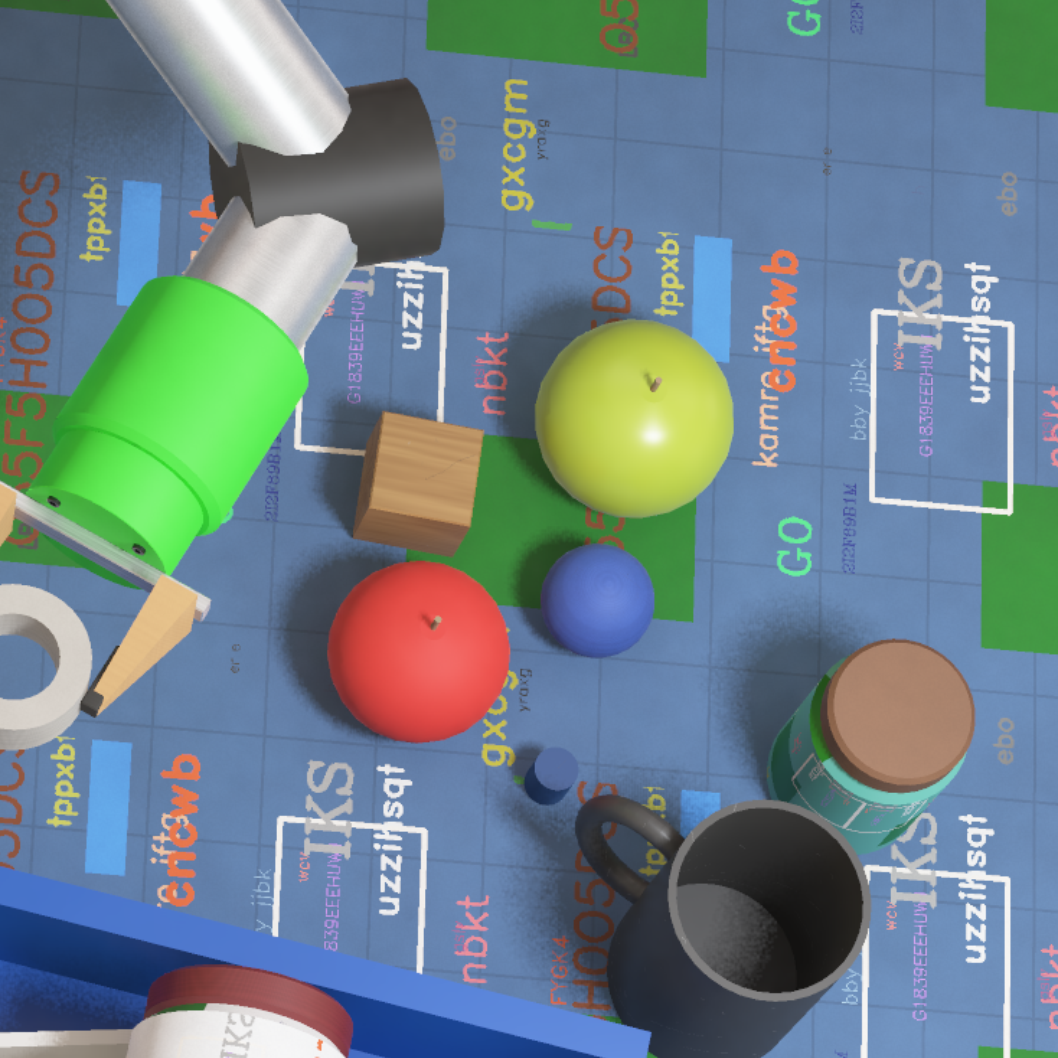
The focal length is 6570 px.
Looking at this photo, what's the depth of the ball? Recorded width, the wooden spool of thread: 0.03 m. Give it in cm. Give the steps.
Actual span ≈ 4.2 cm
Edge pixels: (541, 600), (653, 600)
Apparent span = 653 - 541 = 112 px
Distance from the camera = focal length * actual span / apparent span = 6570 * 4.2 / 112 = 246.4 cm
